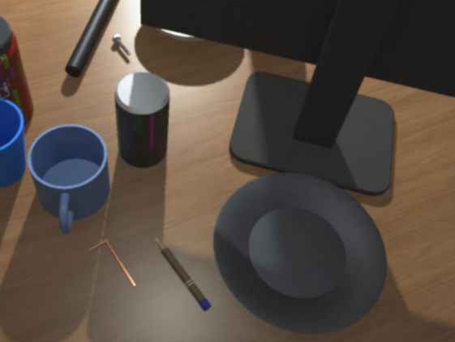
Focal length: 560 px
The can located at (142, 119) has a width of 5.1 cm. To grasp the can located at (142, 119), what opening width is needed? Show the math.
Physical span: about 5.1 cm, as given
Answer: 5.1 cm
